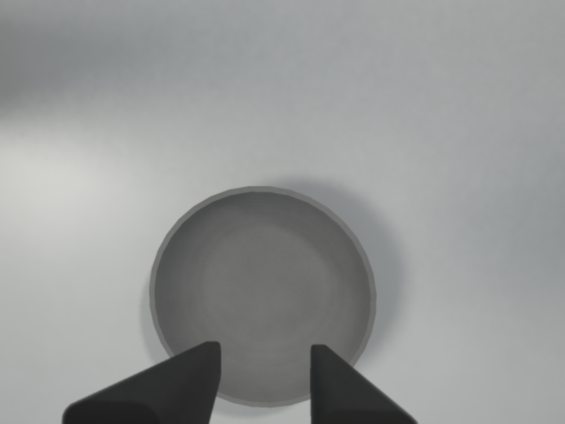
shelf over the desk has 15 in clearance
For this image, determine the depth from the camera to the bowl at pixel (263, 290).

about 10.6 in

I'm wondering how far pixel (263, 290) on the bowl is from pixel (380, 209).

about 3.2 in

